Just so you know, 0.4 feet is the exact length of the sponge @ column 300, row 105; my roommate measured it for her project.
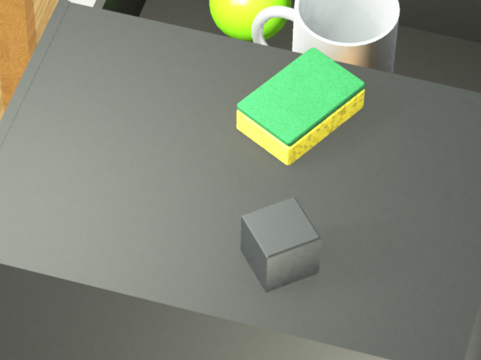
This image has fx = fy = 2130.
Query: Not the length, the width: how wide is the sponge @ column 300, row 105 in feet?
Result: 0.3 feet
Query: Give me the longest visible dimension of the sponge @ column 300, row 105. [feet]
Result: 0.4 feet
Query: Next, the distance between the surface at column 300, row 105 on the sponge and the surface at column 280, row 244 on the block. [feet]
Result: 0.6 feet
